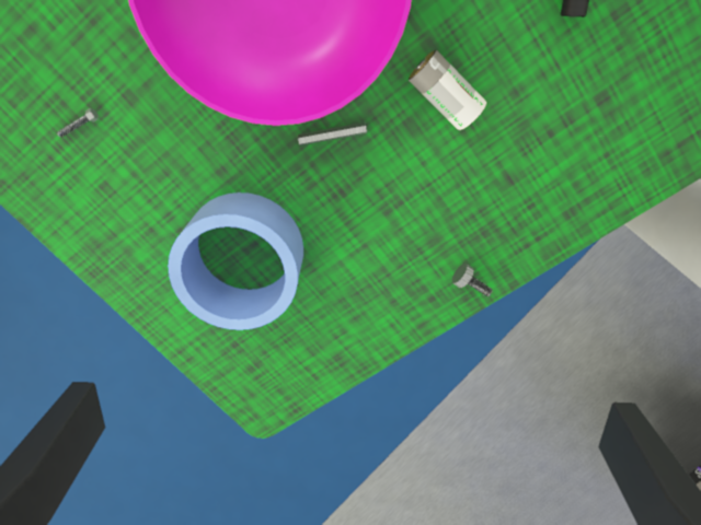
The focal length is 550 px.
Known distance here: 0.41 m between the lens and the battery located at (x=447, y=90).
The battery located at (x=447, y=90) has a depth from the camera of 0.41 m.
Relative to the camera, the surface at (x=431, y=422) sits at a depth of 1.707 m.
